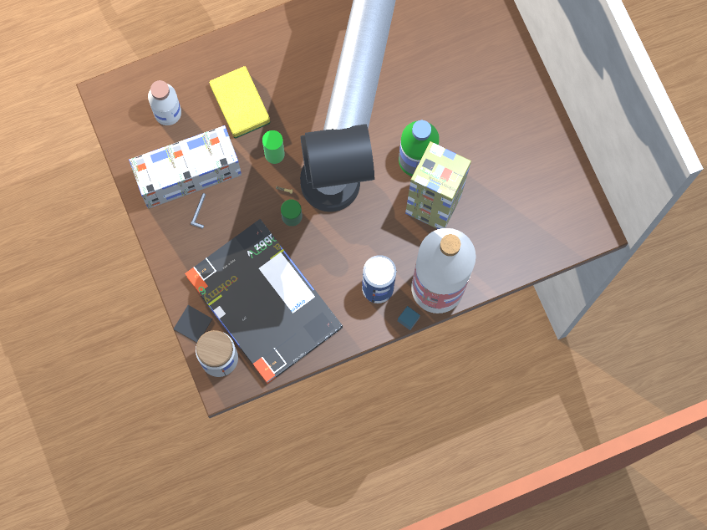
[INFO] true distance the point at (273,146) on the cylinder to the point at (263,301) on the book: 0.26 m
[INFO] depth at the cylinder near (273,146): 2.52 m
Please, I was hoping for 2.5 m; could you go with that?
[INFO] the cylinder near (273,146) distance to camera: 2.52 m
